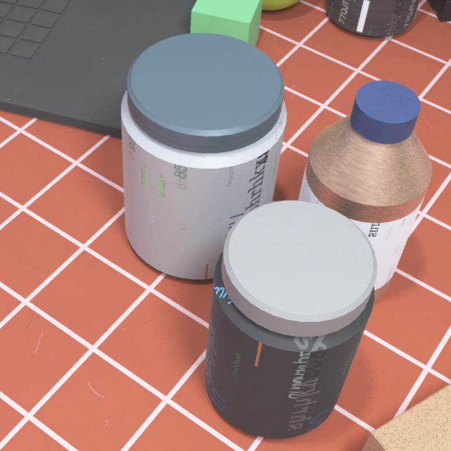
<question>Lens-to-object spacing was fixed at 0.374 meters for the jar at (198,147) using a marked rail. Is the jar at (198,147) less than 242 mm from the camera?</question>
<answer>No.</answer>
